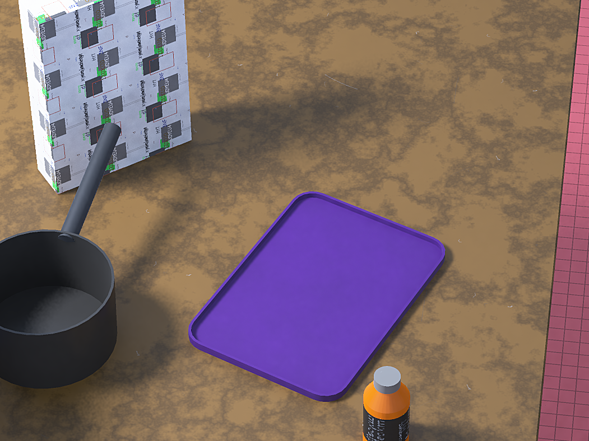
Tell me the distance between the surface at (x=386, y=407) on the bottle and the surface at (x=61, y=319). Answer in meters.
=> Approx. 0.44 meters.
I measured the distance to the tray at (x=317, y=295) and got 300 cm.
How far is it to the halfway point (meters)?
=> 1.5 meters.
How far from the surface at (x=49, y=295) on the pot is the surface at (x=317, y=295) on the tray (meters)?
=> Approx. 0.33 meters.
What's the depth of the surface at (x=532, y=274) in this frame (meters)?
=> Approx. 3.03 meters.
